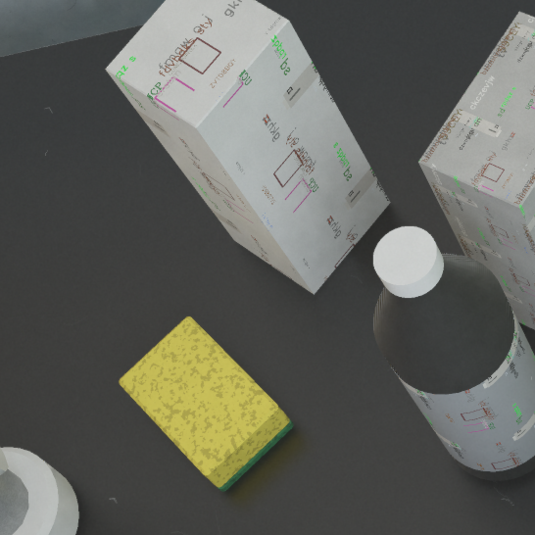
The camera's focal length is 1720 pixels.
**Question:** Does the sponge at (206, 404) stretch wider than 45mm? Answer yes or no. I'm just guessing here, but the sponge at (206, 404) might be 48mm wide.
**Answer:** Yes.

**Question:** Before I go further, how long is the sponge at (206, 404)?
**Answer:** 92mm.

